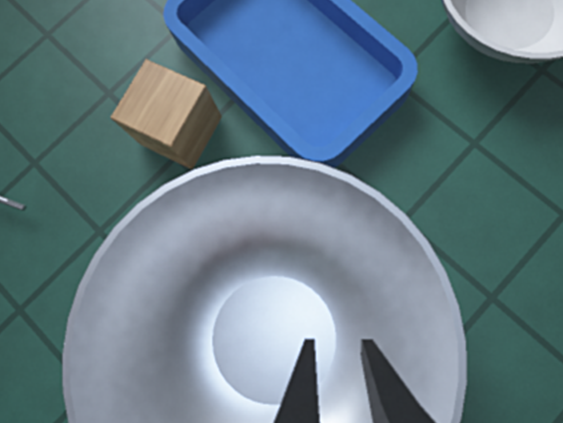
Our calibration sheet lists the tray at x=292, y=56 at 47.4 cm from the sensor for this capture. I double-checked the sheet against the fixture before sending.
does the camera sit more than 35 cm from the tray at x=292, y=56 yes
